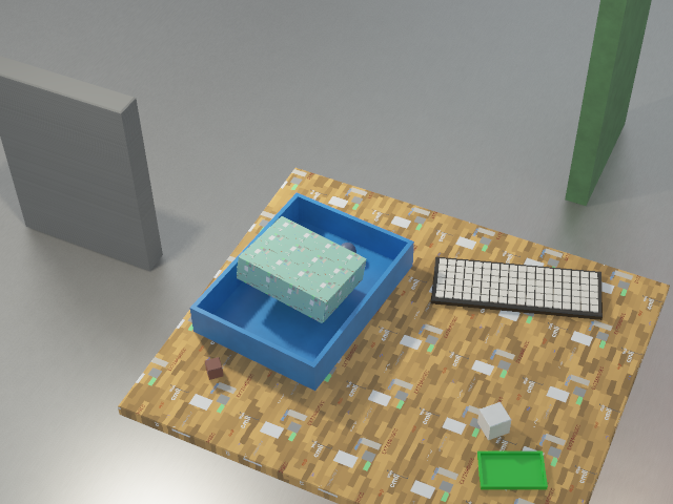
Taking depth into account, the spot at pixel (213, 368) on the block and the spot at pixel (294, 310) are 0.24 meters apart.
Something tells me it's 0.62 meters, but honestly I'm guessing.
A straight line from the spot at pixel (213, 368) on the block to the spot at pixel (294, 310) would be 0.24 meters long.
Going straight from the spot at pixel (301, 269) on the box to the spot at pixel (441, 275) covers 0.32 meters.
